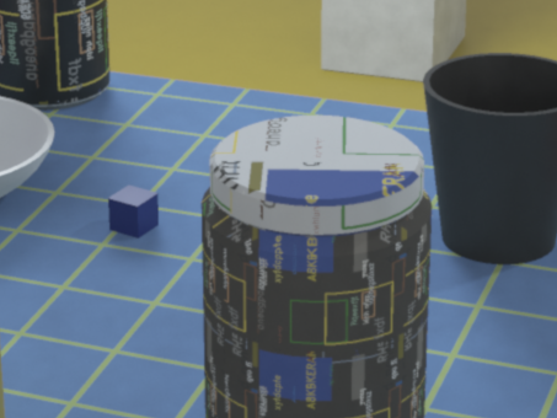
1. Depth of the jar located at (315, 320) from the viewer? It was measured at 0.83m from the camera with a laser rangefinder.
0.83m
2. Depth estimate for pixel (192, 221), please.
roughly 1.17m
